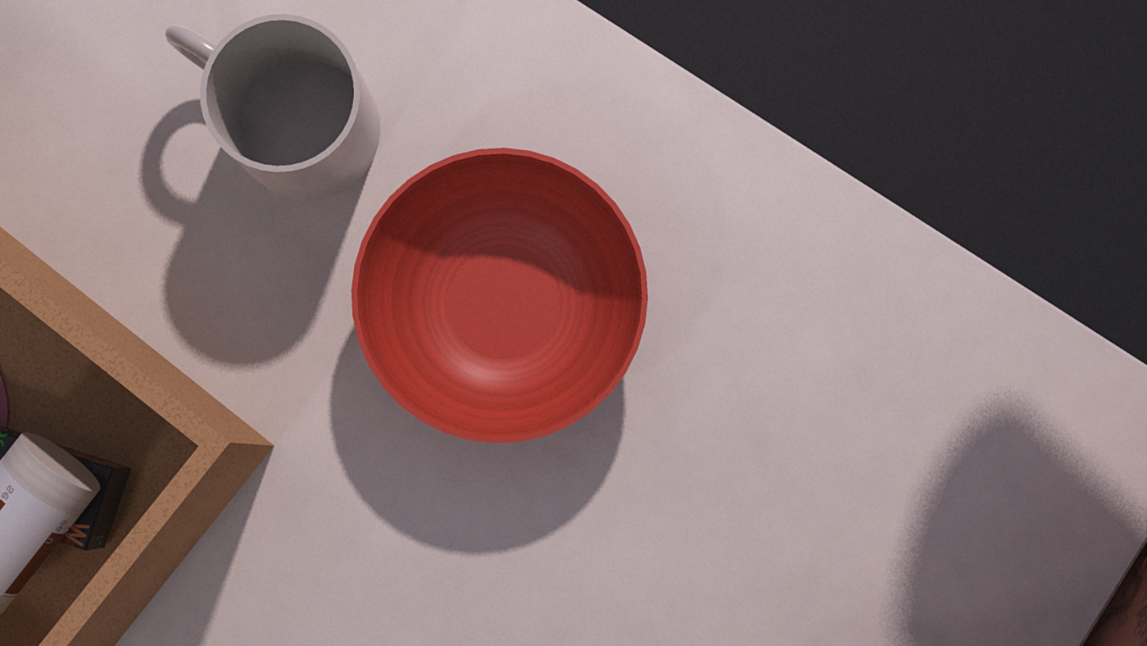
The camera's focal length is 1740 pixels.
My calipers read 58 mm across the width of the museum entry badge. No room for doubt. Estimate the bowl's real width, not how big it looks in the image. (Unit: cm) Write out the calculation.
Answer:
Distance ~ 88.3 cm
Opposite edges: (368, 229), (631, 361)
Apparent span = sqrt((631 - 368)**2 + (361 - 229)**2) = 294 px
Actual span = distance * apparent span / focal length = 88.3 * 294 / 1740 = 14.9 cm
